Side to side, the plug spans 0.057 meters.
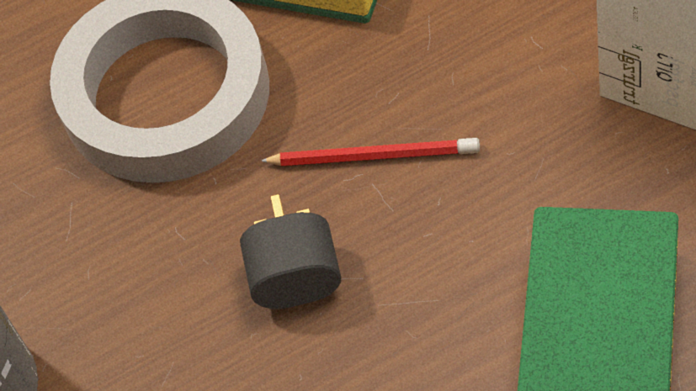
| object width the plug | 0.057 meters |
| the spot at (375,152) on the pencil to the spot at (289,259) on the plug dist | 0.117 meters |
